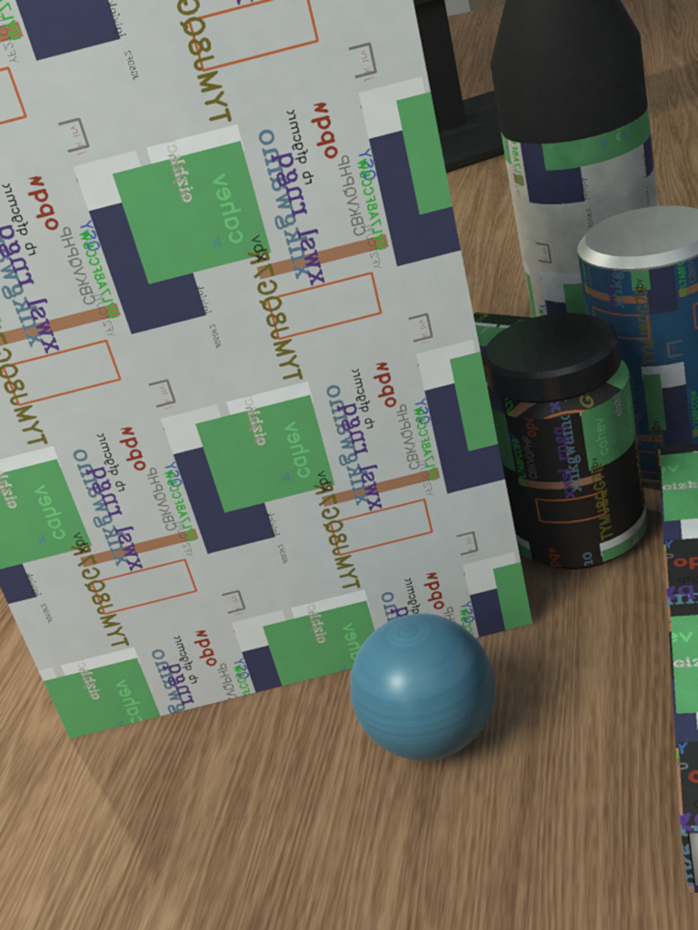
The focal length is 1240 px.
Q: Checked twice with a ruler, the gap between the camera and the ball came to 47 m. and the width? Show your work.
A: 47 m can't be right, so I'll go by the picture.
Depth ≈ 47.3 cm
Edges: (354, 710), (491, 664)
Span in the image = √((491 - 354)² + (710 - 664)²) = 145 px
True span = depth × span in the image / focal length = 47.3 × 145 / 1240 = 5.5 cm
